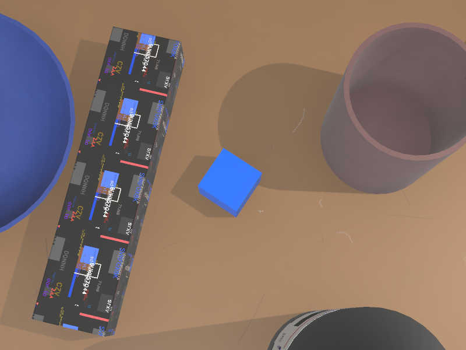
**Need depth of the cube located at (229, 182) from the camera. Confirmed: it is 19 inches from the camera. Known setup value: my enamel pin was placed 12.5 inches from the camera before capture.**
19 inches

